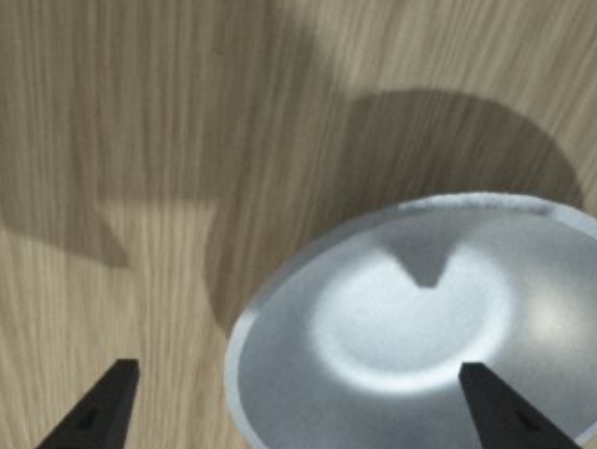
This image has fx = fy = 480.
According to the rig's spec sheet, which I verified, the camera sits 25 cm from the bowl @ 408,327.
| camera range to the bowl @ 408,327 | 25 cm |
